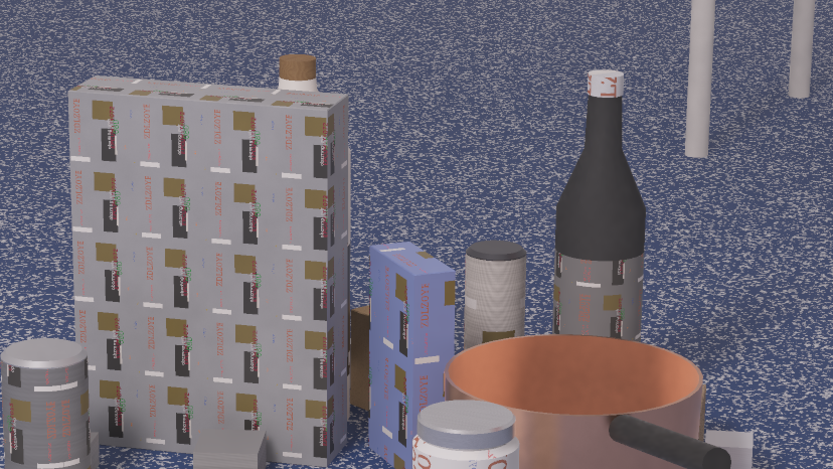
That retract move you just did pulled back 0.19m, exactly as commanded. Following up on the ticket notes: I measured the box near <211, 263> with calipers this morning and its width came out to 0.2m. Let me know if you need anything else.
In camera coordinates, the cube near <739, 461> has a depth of 1.95m.
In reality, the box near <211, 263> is 0.2m wide.
